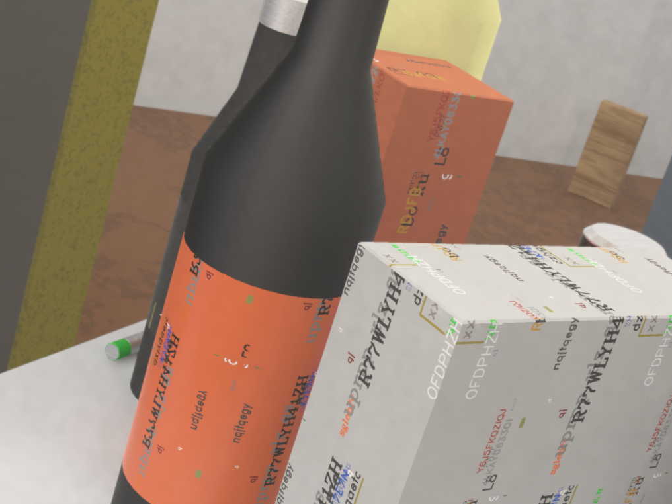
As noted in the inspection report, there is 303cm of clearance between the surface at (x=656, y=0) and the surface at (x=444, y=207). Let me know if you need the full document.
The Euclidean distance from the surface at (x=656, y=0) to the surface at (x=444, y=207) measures 303cm.
